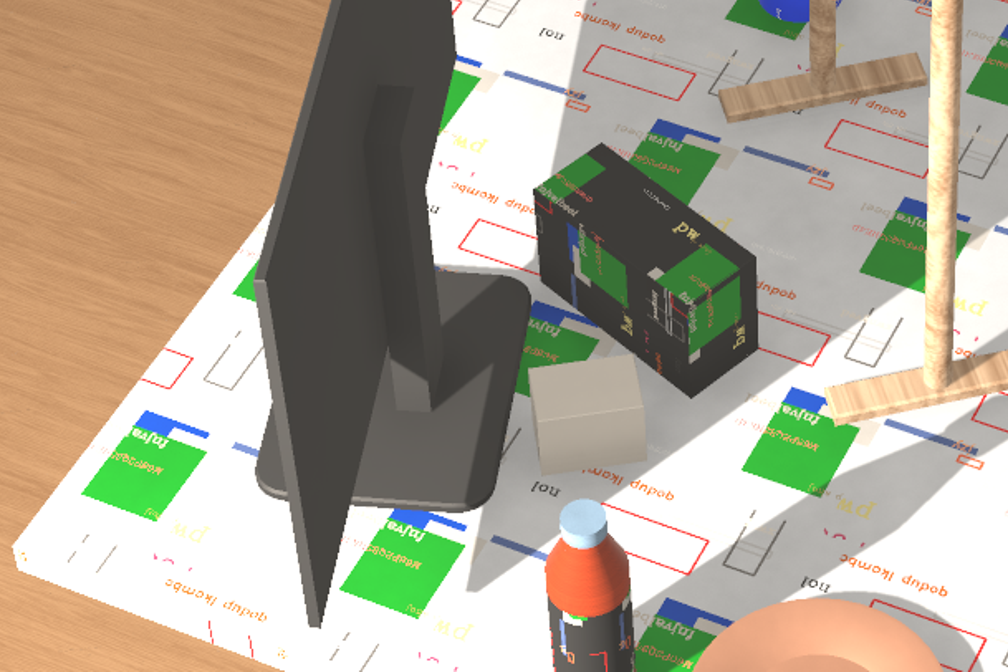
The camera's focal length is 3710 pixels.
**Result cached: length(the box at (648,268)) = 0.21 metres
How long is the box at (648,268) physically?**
0.21 metres.

